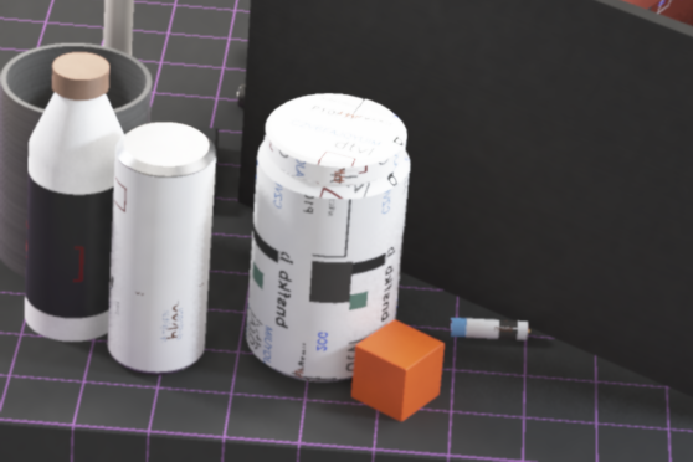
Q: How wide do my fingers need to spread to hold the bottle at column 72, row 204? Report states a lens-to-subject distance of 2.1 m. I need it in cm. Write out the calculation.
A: Depth = 210.0 cm (from the question)
Edge pixels: (27, 193), (112, 199)
Size in pixels = sqrt((112 - 27)^2 + (199 - 193)^2) = 85 px
Focal length ≈ 3100 px
Physical size = depth * size in pixels / focal length = 210.0 * 85 / 3100 = 5.8 cm
